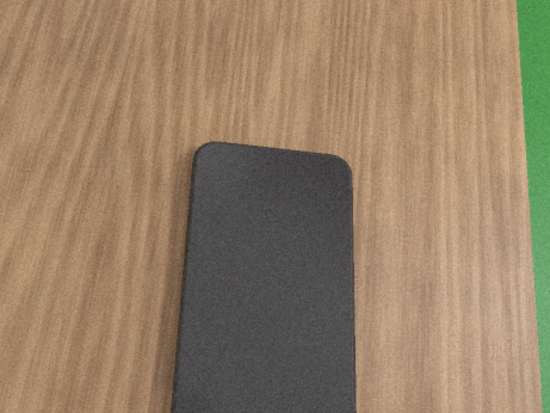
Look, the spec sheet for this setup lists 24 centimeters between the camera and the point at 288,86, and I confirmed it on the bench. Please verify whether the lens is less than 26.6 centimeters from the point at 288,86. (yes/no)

yes

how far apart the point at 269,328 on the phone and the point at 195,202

about 5.4 centimeters

